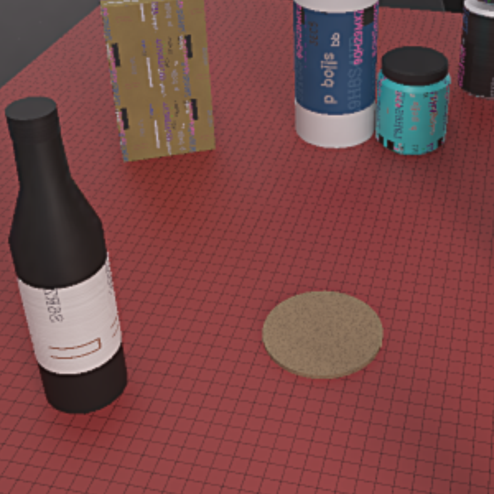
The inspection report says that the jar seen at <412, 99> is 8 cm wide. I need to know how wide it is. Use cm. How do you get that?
Actual size = 8.0 cm (as stated)
There's nothing to calculate: the width is 8.0 cm.
